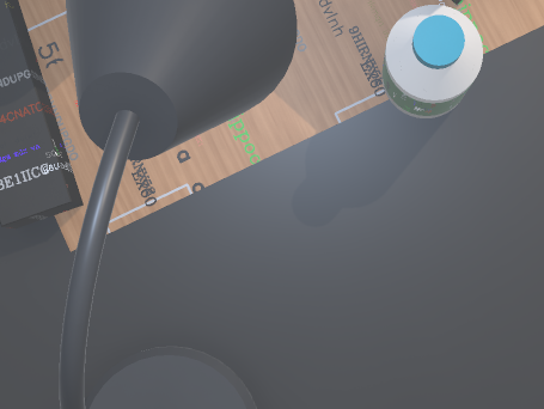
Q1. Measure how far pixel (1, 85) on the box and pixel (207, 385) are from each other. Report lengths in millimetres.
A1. 241

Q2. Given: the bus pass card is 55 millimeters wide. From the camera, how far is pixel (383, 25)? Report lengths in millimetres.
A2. 837

